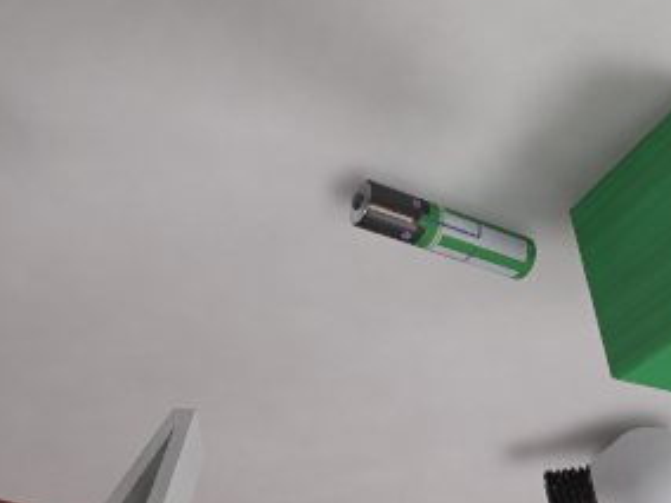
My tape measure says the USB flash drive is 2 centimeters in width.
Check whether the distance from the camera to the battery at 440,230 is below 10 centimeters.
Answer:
Nope.
